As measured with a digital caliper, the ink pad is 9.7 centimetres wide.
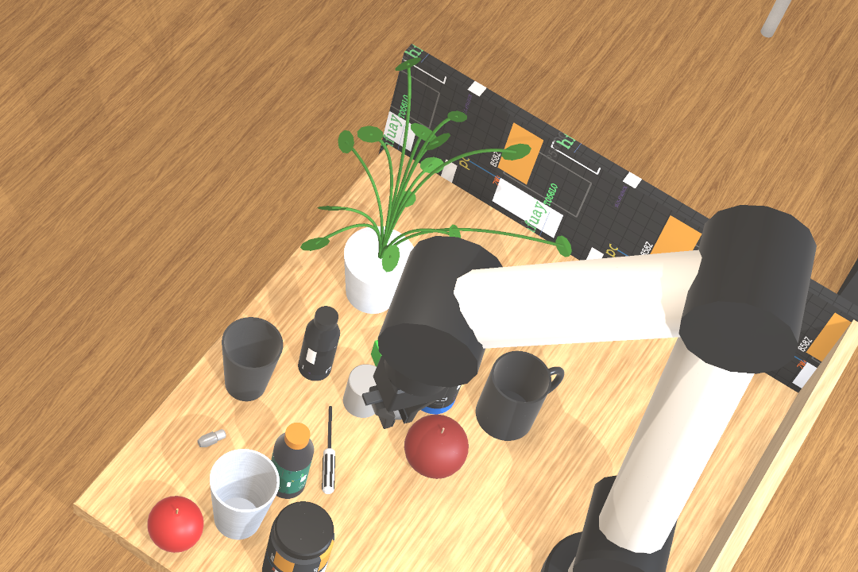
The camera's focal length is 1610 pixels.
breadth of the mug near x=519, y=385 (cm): 8
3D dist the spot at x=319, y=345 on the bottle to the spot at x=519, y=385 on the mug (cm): 28
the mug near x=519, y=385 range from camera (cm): 213
